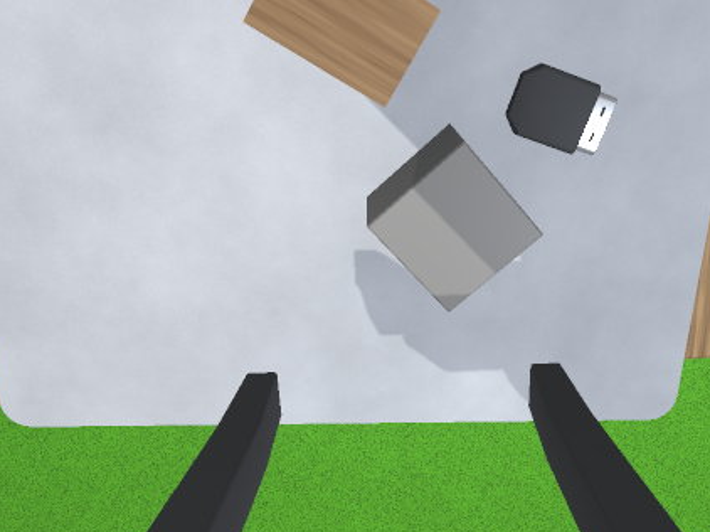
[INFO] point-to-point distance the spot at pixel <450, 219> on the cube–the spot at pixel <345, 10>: 3.1 inches.
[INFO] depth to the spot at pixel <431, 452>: 52 inches.
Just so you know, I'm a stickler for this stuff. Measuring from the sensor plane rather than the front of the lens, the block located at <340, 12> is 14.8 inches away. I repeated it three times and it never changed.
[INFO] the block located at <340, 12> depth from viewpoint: 14.8 inches.
